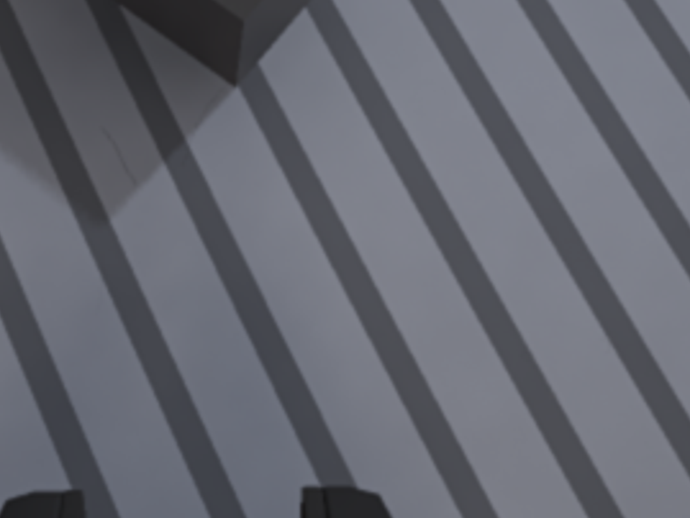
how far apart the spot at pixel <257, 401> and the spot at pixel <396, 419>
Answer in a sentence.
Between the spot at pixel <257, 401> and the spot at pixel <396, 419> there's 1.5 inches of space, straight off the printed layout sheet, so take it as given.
I'll go with the given 1.5 inches.
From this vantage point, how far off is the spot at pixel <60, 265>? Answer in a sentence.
That's 13.1 inches.
